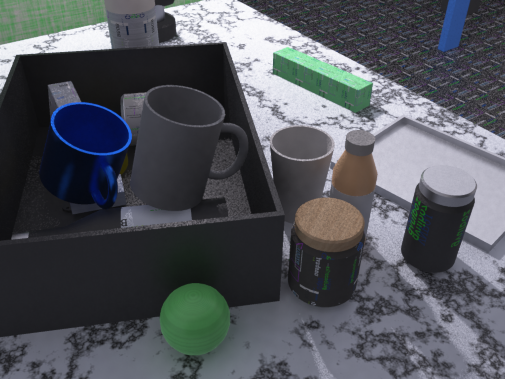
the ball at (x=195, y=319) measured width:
0.064 m.
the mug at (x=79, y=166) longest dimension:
0.117 m.
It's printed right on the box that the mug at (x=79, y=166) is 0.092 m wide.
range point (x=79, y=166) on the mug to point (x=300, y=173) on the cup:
0.265 m.
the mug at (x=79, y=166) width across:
0.092 m.
